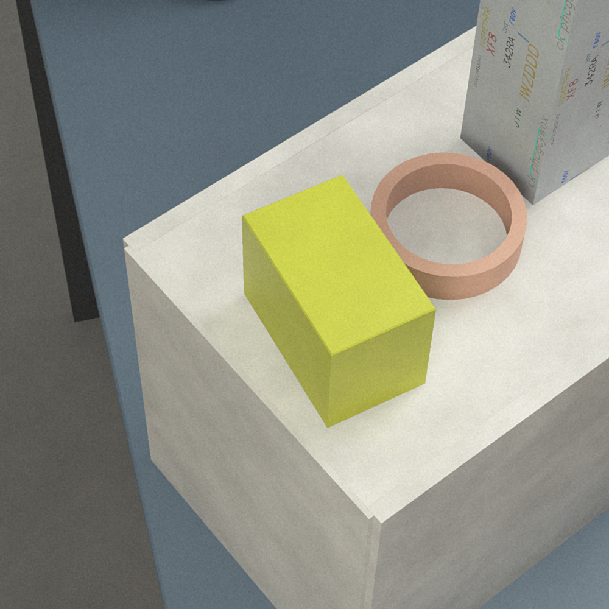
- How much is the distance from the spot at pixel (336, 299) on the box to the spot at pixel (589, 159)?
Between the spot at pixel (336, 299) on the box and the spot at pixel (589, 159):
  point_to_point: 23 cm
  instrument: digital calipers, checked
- 23 cm
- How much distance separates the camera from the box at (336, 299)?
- ~87 cm
